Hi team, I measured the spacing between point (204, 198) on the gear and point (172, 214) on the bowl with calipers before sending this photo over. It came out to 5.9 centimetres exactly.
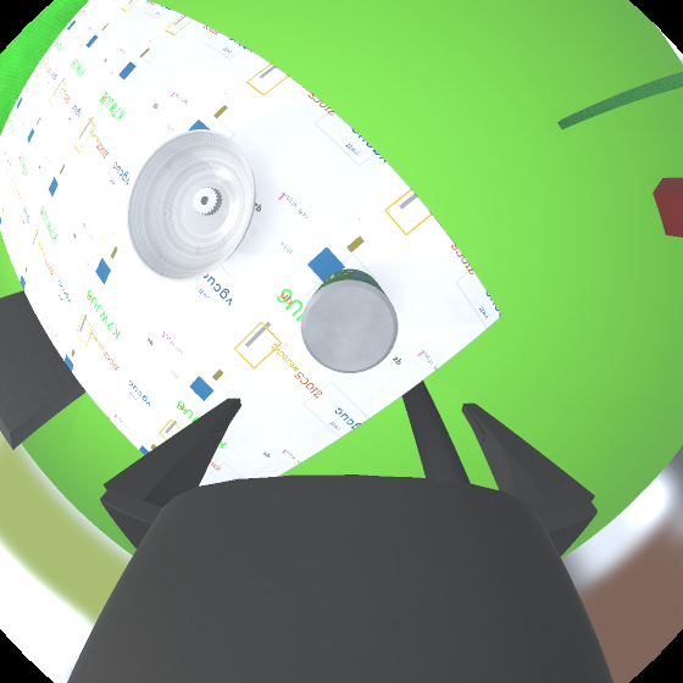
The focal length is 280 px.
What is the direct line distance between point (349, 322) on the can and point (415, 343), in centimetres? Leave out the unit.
16.7
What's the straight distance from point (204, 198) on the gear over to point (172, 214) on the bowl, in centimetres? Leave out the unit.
5.9
